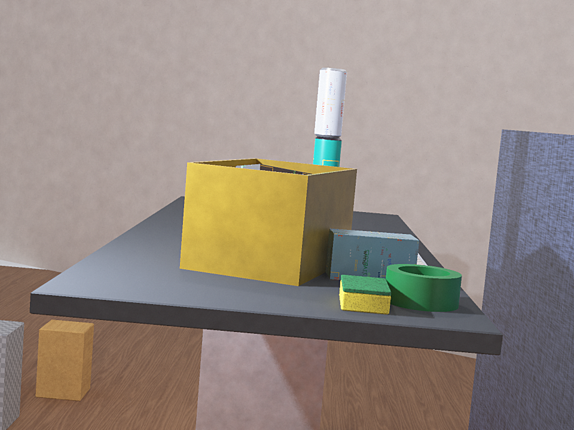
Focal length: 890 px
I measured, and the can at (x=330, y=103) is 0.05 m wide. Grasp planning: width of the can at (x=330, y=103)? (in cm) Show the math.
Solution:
Physical size ≈ 5.0 cm (as stated)
Answer: 5.0 cm
